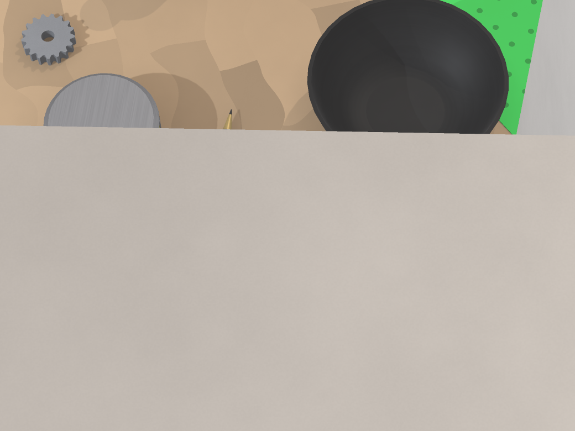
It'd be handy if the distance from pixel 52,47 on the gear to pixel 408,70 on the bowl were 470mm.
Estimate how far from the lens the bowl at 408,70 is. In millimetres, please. 1369mm
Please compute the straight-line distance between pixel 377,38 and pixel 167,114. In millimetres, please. 168mm
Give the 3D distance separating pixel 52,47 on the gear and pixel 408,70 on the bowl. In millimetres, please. 271mm
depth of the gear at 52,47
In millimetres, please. 1377mm
